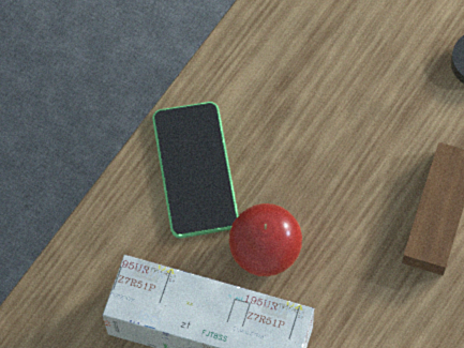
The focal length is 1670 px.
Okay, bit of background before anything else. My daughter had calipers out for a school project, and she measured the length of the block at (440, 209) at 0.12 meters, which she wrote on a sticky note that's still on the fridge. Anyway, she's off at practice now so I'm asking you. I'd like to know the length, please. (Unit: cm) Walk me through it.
True span = 12.0 cm (as stated)
Answer: 12.0 cm
